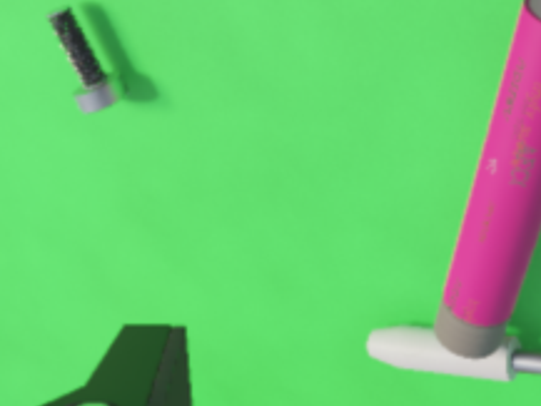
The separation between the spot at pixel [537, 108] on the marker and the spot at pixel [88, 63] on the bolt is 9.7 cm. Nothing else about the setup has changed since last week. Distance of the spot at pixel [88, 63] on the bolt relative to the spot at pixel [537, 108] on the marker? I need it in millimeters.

97

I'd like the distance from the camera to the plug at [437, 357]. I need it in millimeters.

204

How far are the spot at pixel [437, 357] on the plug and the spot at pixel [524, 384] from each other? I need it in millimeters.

21

